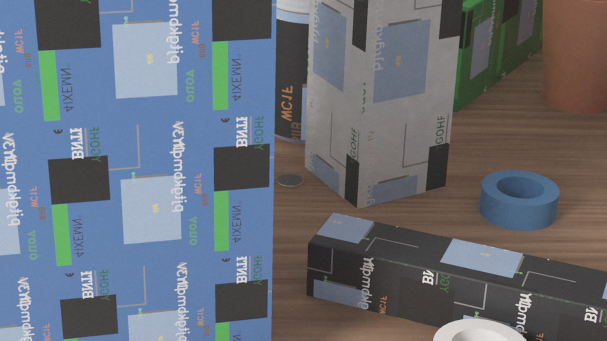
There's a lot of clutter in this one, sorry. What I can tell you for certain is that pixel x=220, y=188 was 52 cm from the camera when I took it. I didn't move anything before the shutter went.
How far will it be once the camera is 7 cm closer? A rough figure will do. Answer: That comes to 45 cm.
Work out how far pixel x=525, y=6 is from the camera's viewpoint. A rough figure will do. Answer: That's 97 cm.
